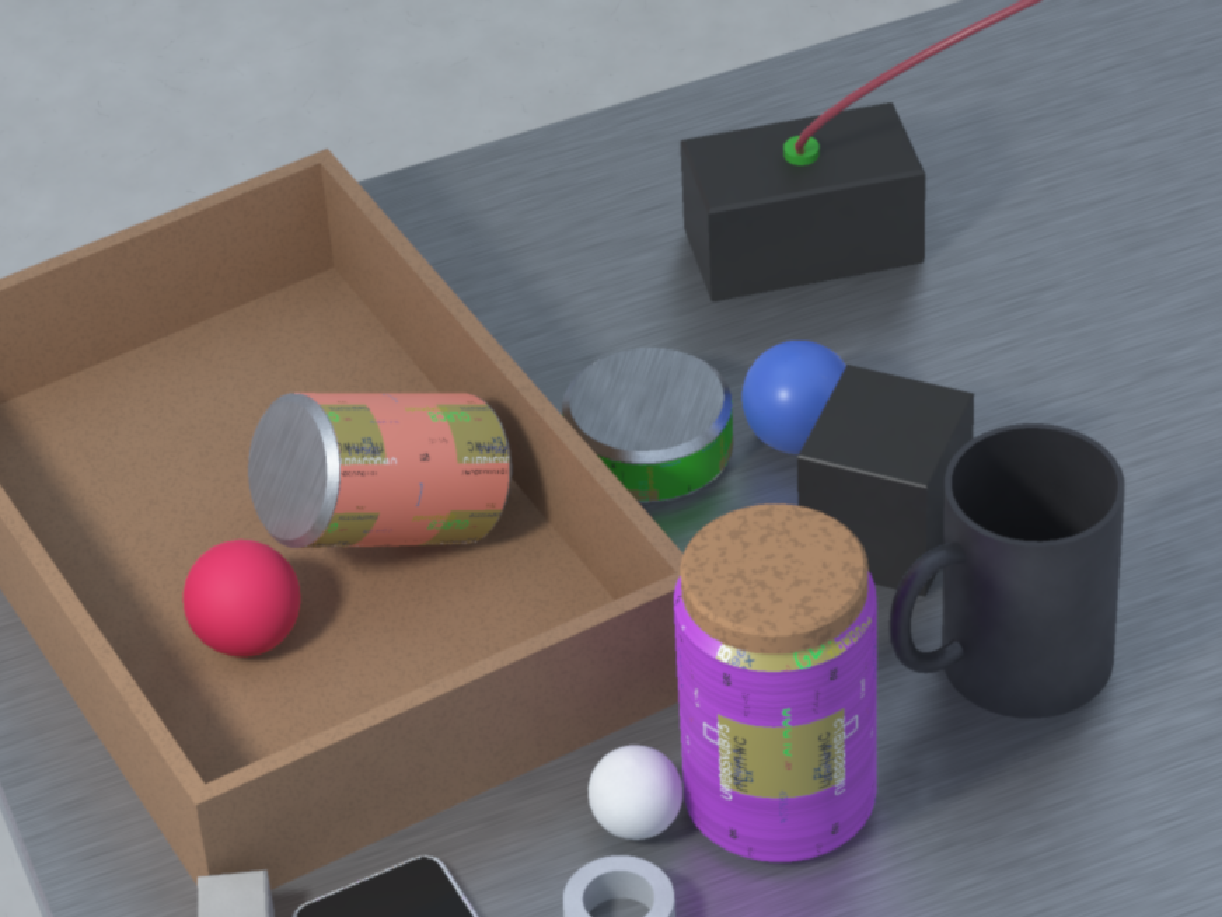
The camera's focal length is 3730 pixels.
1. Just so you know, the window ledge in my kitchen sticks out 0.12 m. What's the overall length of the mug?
0.13 m
